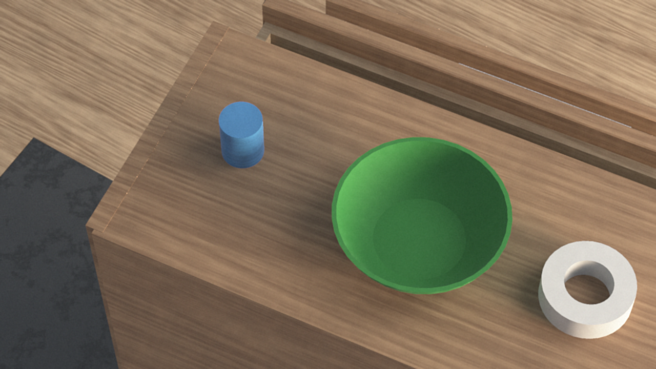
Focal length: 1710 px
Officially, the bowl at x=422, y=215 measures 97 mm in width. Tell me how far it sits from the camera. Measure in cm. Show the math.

Real size = 9.7 cm (from the question)
Edge pixels: (331, 215), (512, 215)
Apparent size = 512 - 331 = 181 px
Depth = focal length * real size / apparent size = 1710 * 9.7 / 181 = 91.6 cm
